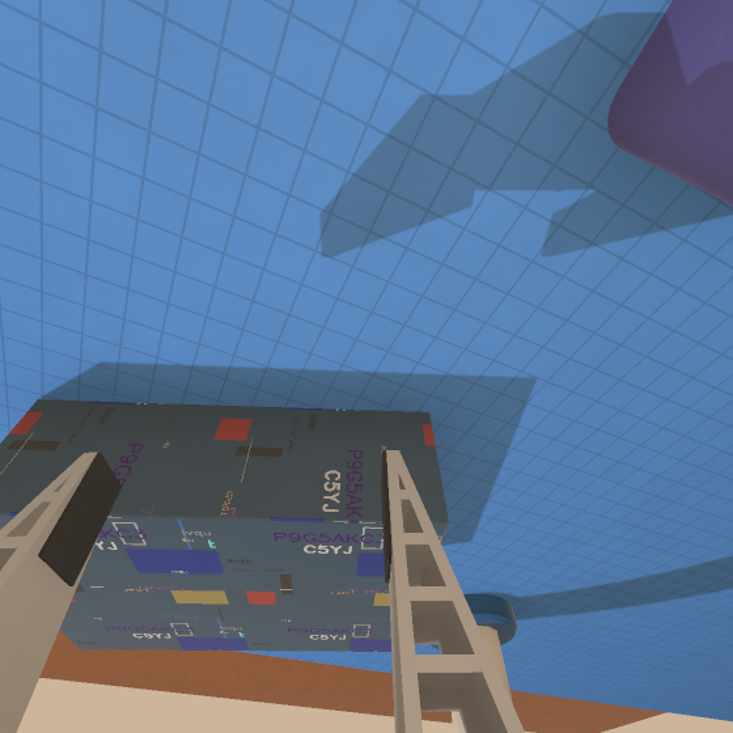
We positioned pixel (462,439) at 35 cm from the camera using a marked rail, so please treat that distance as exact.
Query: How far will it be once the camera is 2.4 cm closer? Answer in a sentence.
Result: That would be 32.6 cm.
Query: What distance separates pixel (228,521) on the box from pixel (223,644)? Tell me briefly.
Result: 19.9 cm
